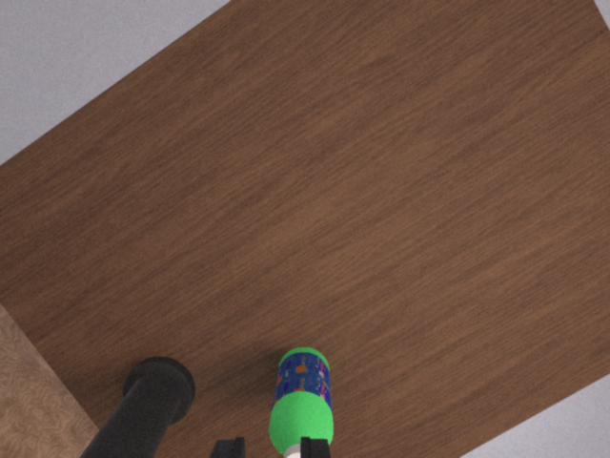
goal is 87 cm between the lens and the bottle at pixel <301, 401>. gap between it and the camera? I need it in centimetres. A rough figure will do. 49
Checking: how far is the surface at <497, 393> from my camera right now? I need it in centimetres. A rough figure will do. 63
